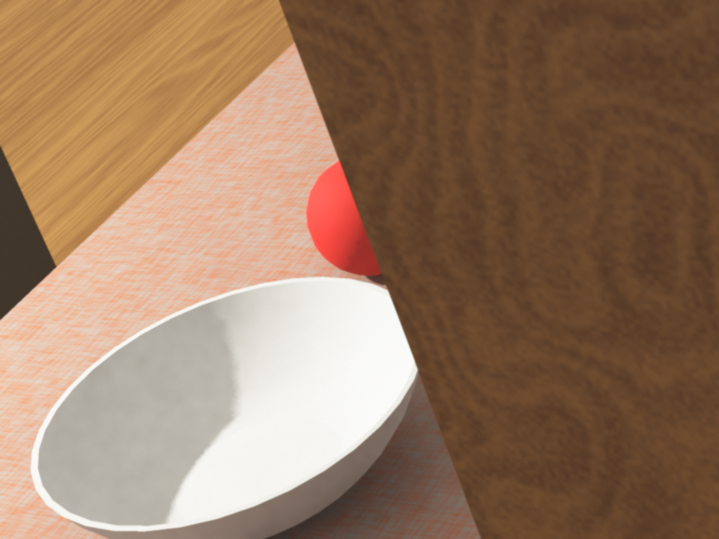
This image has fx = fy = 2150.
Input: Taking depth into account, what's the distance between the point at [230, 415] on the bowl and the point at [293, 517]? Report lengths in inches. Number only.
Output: 5
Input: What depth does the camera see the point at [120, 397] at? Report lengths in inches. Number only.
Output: 38.7
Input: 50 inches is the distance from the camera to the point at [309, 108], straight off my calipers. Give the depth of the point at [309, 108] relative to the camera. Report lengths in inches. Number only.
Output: 50
